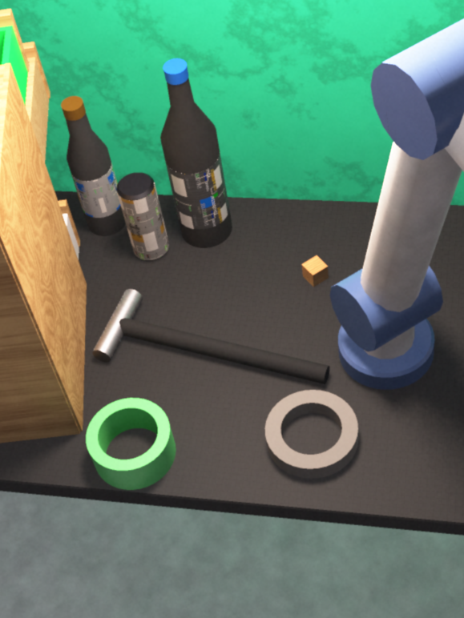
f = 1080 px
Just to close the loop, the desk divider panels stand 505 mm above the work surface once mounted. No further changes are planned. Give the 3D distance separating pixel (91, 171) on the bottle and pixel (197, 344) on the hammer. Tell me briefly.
Roughly 292 mm in a straight line.
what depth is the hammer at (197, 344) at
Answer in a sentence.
It's about 1441 mm away.
